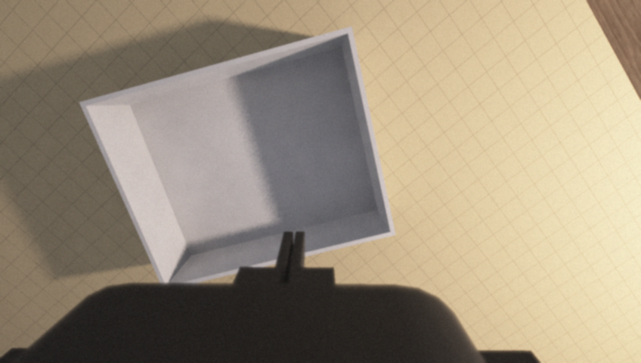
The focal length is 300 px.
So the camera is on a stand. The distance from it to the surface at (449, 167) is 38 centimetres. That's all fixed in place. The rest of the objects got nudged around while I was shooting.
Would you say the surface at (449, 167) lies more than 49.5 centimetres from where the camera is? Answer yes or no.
no

